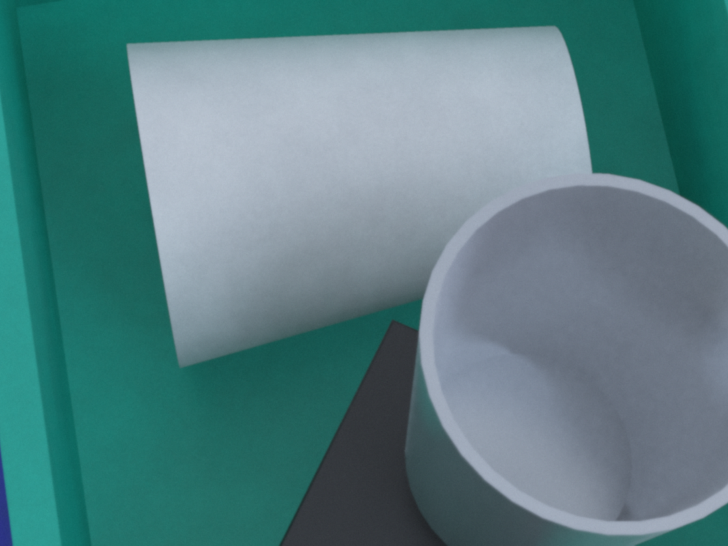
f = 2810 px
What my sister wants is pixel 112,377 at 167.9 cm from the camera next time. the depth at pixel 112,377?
77.7 cm
